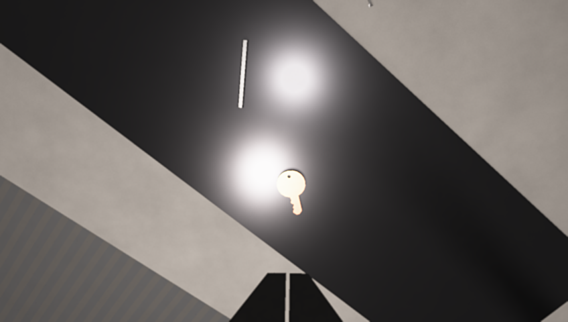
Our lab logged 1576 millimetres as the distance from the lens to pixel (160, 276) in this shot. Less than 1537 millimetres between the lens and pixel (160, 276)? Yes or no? No.
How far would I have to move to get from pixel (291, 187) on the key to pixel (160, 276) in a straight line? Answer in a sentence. Between pixel (291, 187) on the key and pixel (160, 276), the distance is 1331 millimetres.
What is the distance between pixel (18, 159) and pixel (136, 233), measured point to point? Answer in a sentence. A string stretched from pixel (18, 159) to pixel (136, 233) would measure 144 millimetres.
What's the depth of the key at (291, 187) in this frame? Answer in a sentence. The key at (291, 187) is at a depth of 418 millimetres.
